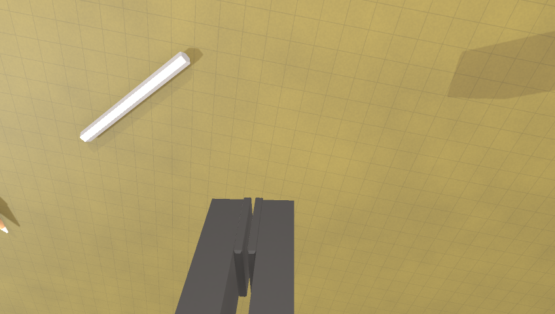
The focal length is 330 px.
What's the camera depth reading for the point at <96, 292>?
About 22.7cm
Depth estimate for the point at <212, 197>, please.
About 17.2cm
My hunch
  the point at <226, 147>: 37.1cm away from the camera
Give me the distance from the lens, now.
About 15.6cm
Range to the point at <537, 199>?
About 15.5cm
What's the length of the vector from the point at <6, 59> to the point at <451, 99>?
About 19.2cm
